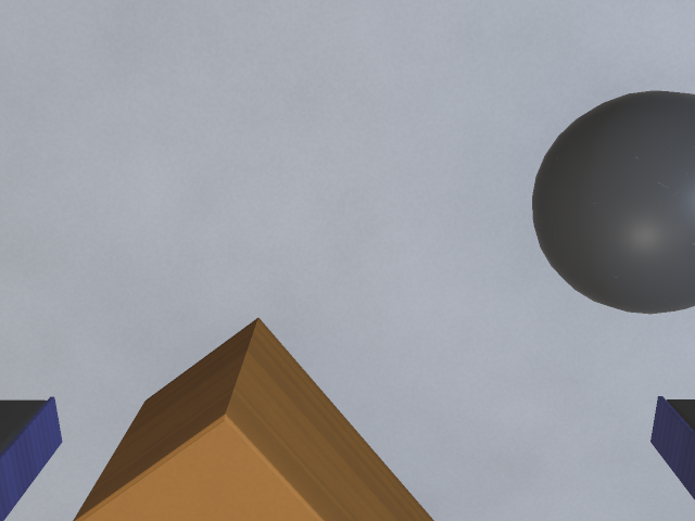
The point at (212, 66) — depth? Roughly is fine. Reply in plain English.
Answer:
Depth: 0.14 meters.
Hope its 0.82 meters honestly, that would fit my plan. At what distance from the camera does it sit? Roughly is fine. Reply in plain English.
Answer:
Approximately 0.14 meters.
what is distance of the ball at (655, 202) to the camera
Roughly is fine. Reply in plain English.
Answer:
0.1 meters or so.
